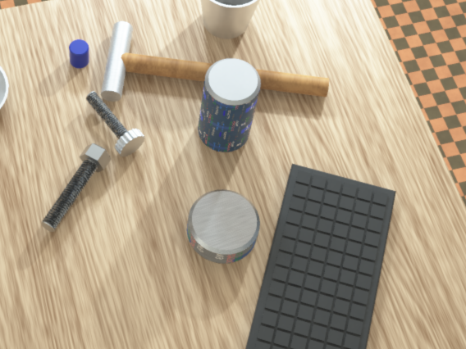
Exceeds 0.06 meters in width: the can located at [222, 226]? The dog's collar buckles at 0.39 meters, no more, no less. Yes
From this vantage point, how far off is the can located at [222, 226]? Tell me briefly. The distance from the camera to the can located at [222, 226] is 1.23 meters.
